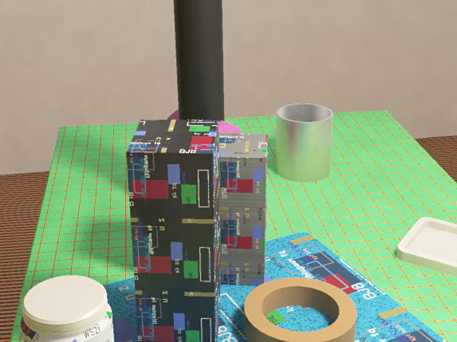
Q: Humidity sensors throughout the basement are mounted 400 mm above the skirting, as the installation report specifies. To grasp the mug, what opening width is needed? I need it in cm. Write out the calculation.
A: Distance from the camera ~ 103.5 cm
Endpoints: (276, 141), (331, 144)
Apparent size = sqrt((331 - 276)**2 + (144 - 141)**2) = 55 px
Focal length ~ 730 px
Real size = distance from the camera * apparent size / focal length = 103.5 * 55 / 730 = 7.8 cm
